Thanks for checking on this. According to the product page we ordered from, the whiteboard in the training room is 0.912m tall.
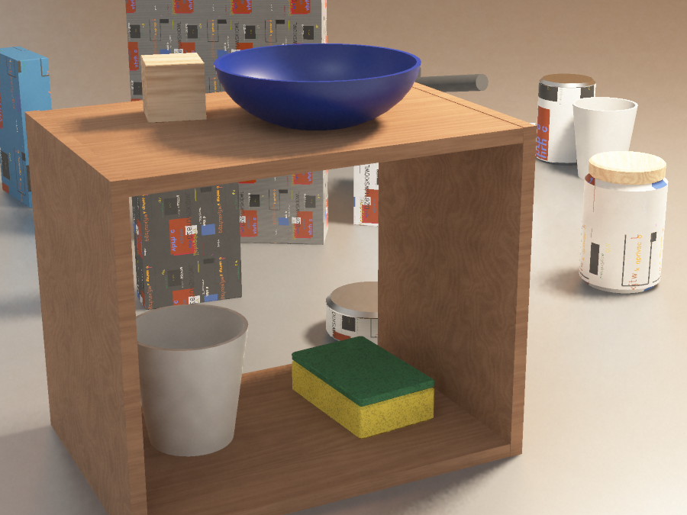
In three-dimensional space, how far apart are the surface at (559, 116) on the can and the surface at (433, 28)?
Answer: around 1.125m
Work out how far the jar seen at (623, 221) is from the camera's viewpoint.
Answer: around 1.24m
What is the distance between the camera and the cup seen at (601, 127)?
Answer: around 1.61m
